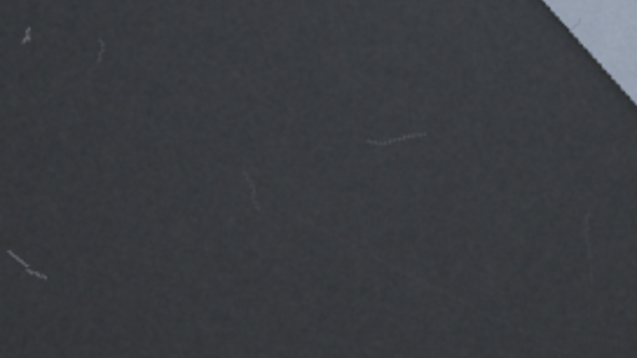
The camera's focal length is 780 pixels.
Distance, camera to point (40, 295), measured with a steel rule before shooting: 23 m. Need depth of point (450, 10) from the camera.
20.6 centimeters
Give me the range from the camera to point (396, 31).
20.8 centimeters
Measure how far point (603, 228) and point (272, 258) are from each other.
8.9 centimeters
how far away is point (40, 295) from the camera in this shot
That 23 m doesn't fit this picture. I'd estimate 22.6 centimeters.
